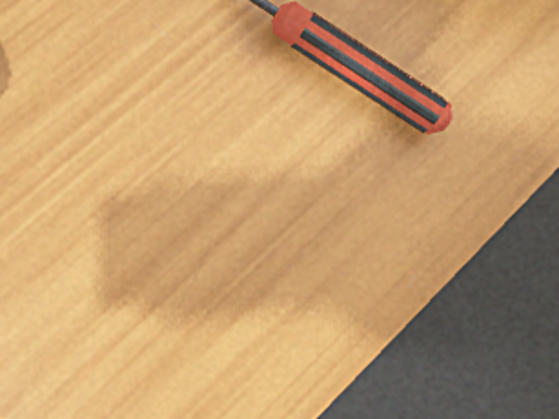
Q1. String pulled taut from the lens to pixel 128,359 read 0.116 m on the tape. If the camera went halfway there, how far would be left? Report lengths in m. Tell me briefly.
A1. That would be 0.058 m.

